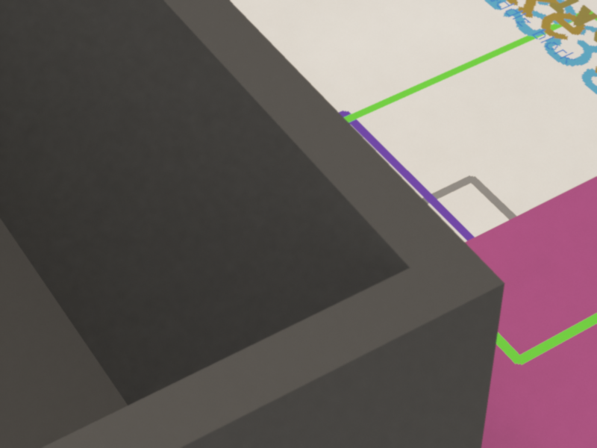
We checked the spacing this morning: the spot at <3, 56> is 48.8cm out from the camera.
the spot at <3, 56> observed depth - 48.8cm.
